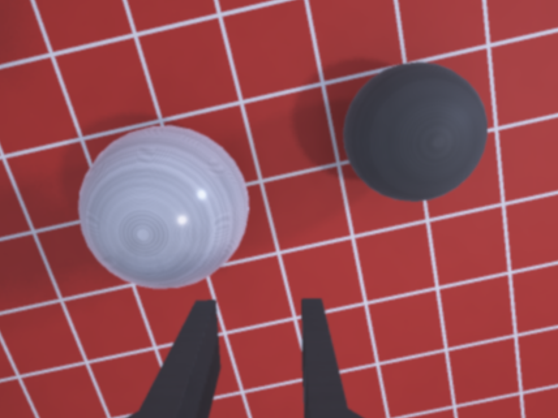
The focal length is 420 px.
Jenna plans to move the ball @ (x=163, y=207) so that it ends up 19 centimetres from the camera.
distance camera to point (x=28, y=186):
18 centimetres
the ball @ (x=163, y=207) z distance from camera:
12 centimetres
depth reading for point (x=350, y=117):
14 centimetres
